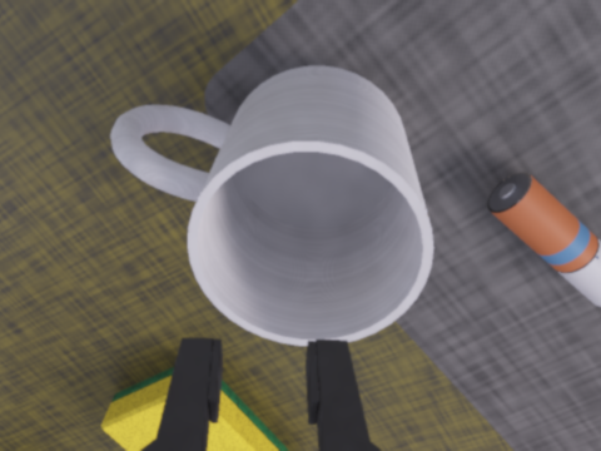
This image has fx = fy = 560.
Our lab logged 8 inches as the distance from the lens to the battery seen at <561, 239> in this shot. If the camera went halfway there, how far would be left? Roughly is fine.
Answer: 4 inches
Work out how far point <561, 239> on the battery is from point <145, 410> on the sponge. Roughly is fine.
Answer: ~8 inches
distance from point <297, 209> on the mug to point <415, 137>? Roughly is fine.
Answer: ~2 inches
